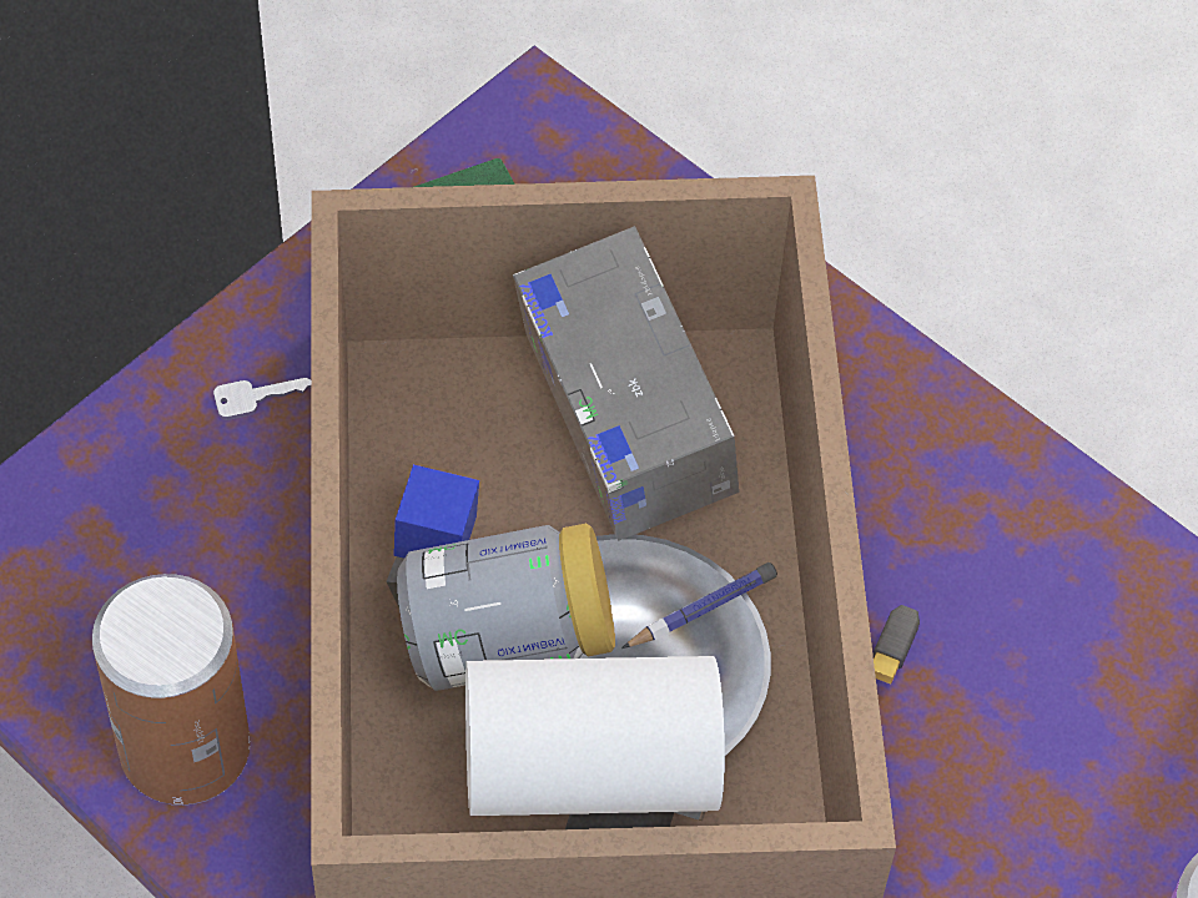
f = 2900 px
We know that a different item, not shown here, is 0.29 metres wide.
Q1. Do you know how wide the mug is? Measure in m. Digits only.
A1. 0.07

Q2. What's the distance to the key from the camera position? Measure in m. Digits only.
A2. 1.57

